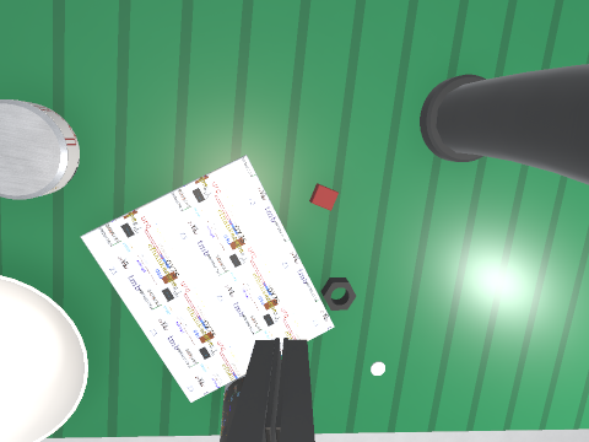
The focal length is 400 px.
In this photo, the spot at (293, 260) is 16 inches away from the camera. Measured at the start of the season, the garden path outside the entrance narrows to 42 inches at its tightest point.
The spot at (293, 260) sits 16 inches from the camera.
